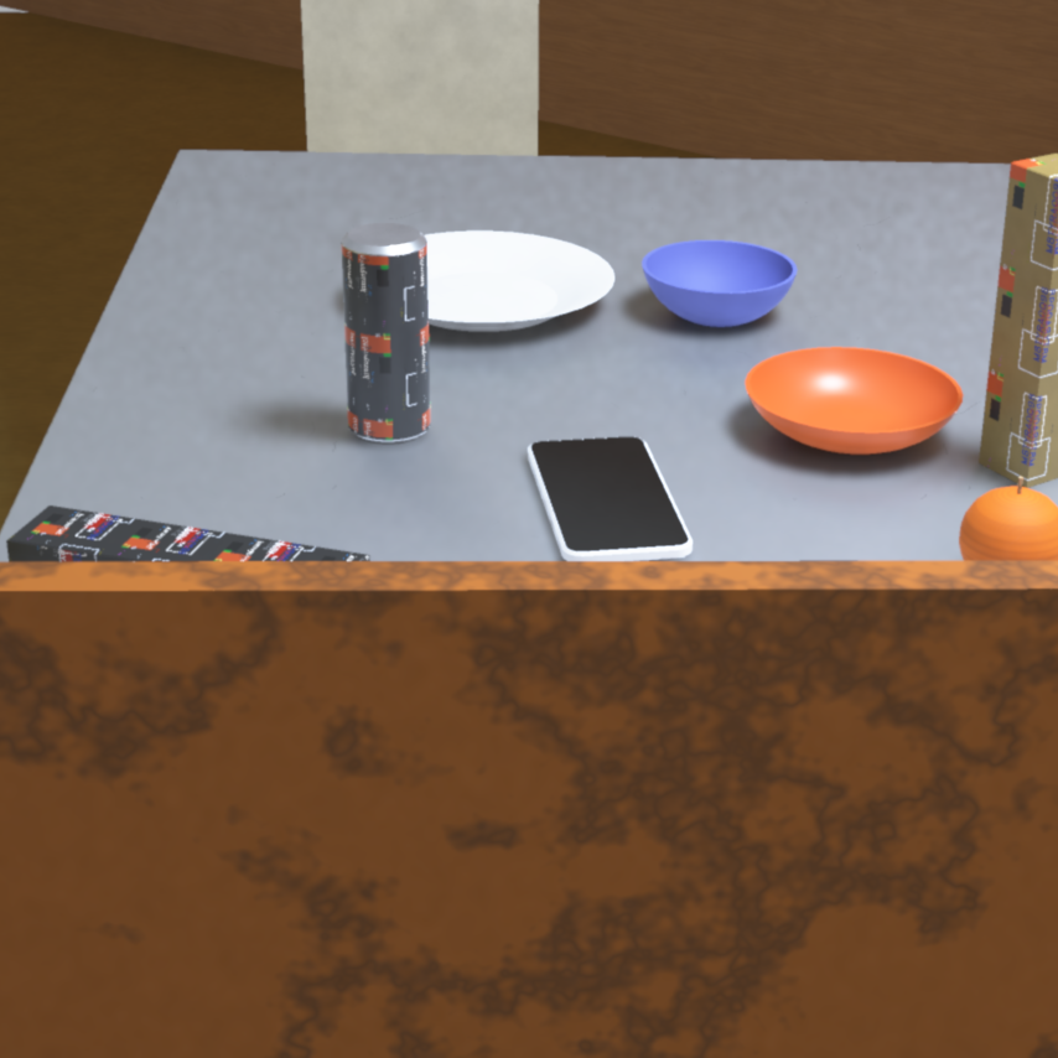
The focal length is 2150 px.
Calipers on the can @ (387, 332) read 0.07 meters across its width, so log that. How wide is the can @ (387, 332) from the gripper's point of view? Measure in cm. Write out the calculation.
Actual span: about 7.0 cm (given)
There's nothing to calculate: the width is 7.0 cm.
